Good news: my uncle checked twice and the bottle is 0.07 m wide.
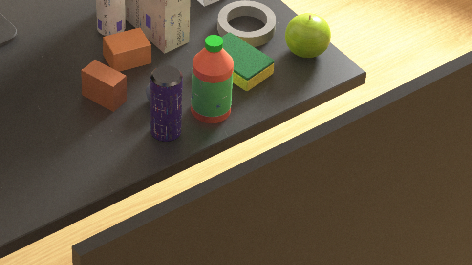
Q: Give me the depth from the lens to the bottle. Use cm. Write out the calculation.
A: True size = 7.0 cm, as given
Edge pixels: (192, 78), (232, 80)
Size in the image = √((232 − 192)² + (80 − 78)²) = 40 px
Focal length ≈ 1360 px
Distance from the camera = focal length × true size / size in the image = 1360 × 7.0 / 40 = 238.0 cm
